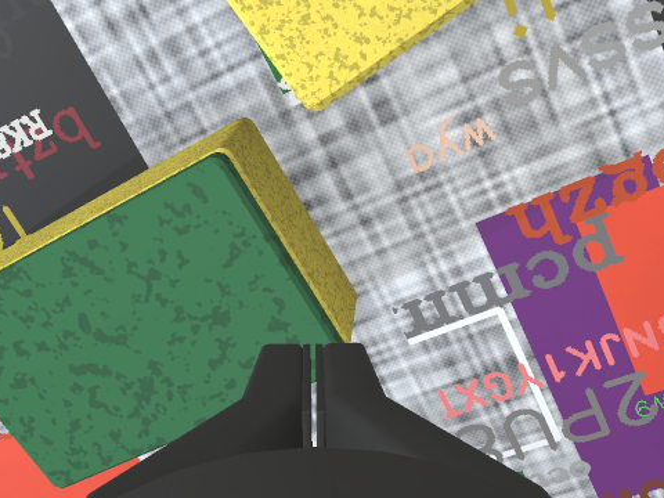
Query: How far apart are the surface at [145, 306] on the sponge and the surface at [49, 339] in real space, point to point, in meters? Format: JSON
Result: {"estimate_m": 0.027}
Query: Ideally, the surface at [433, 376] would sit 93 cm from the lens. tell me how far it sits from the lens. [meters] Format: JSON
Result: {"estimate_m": 0.223}
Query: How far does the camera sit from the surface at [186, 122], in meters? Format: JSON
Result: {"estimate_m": 0.199}
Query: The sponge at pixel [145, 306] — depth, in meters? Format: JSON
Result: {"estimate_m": 0.181}
